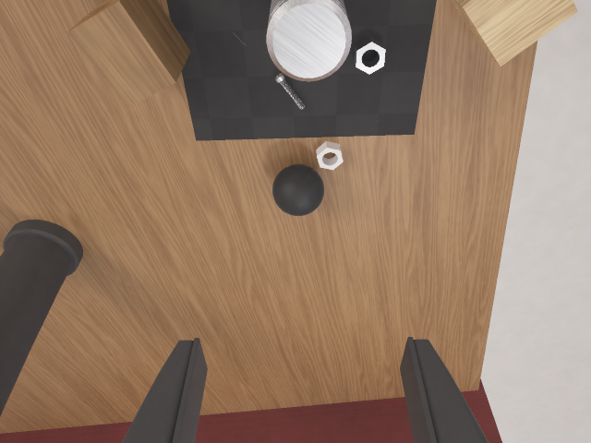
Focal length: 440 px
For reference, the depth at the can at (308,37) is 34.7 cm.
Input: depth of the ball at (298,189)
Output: roughly 58.3 cm
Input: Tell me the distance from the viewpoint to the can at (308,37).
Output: 34.7 cm
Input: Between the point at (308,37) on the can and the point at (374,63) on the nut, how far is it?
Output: roughly 20.2 cm
